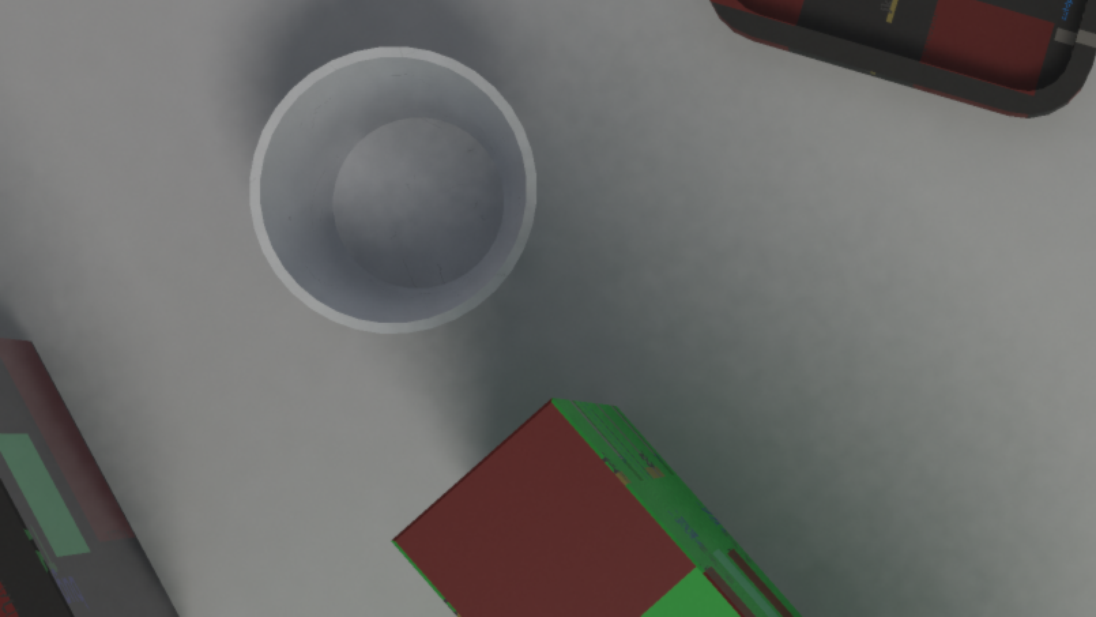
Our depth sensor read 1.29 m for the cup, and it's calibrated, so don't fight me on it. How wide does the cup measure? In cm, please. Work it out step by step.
Depth = 129.0 cm, as given
Edge pixels: (249, 190), (535, 190)
Apparent span = 535 - 249 = 286 px
Focal length ~ 4470 px
Physical span = depth * apparent span / focal length = 129.0 * 286 / 4470 = 8.3 cm
